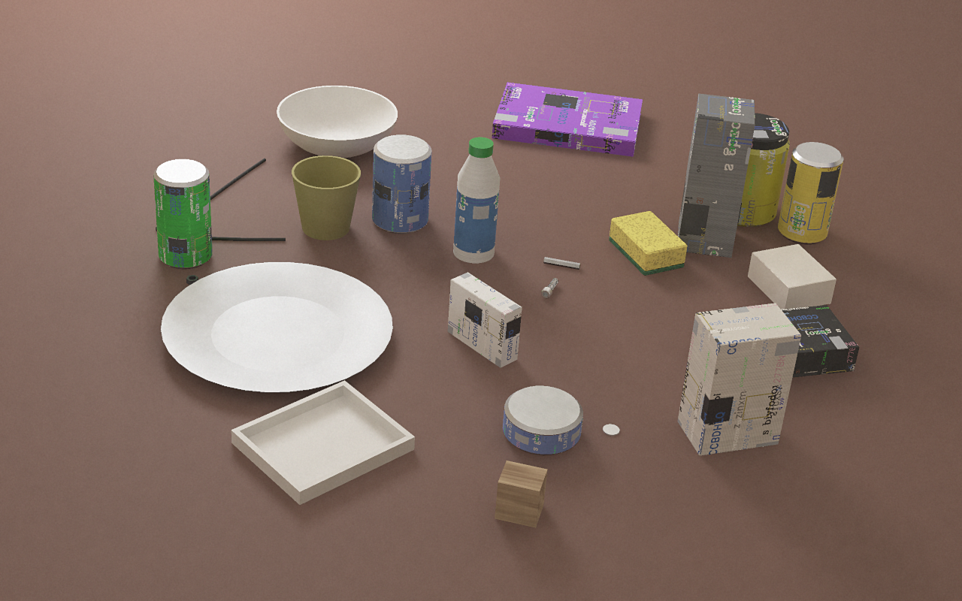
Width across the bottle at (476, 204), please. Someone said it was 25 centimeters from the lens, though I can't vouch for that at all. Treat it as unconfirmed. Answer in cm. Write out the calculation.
Distance from the camera ≈ 191.8 cm
Edge pixels: (456, 198), (497, 201)
Span in pixels = sqrt((497 - 456)^2 + (201 - 198)^2) = 41 px
Focal length ≈ 1550 px
Physical span = distance from the camera * span in pixels / focal length = 191.8 * 41 / 1550 = 5.1 cm
